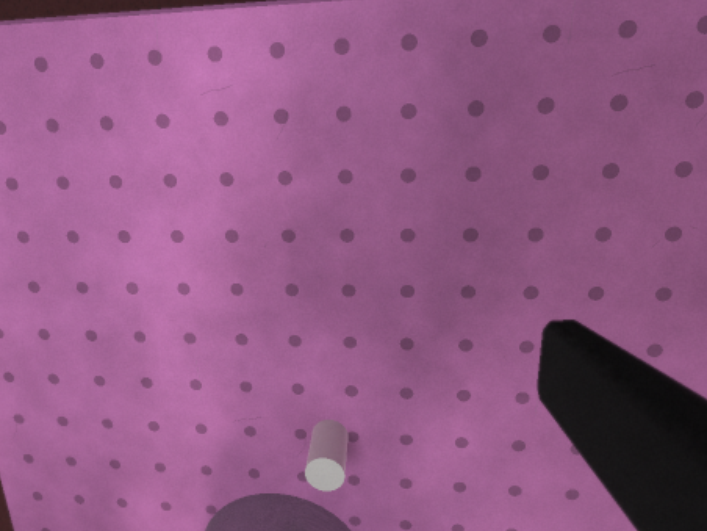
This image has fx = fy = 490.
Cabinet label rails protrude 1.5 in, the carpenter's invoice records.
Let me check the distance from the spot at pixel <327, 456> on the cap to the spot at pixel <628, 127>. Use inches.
7
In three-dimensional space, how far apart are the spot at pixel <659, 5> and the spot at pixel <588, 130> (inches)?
1.8
